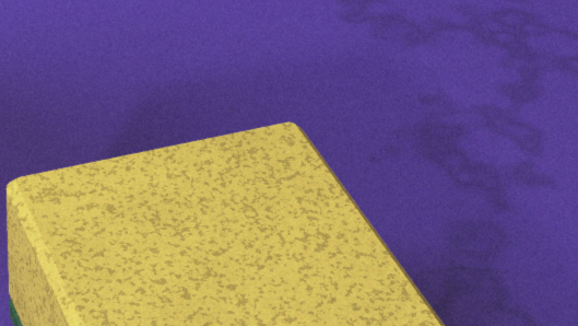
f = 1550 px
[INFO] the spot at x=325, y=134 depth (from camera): 0.4 m
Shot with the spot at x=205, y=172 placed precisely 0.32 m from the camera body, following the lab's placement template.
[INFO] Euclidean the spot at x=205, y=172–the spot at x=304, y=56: 0.11 m
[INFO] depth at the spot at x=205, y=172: 0.32 m
